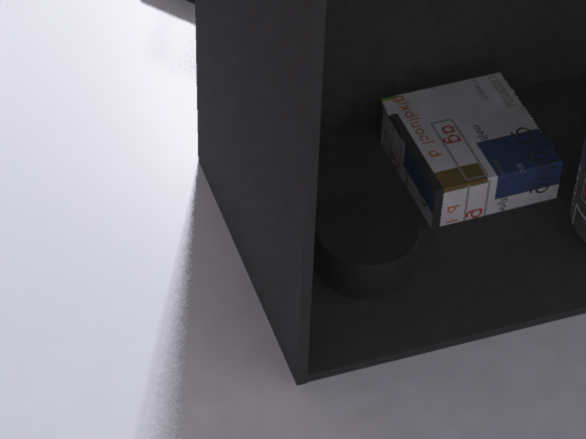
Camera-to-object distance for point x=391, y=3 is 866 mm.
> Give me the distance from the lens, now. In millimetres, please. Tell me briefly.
866 mm from the camera.
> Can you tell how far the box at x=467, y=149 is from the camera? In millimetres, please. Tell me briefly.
863 mm.
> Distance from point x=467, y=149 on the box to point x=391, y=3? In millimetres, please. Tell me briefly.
87 mm
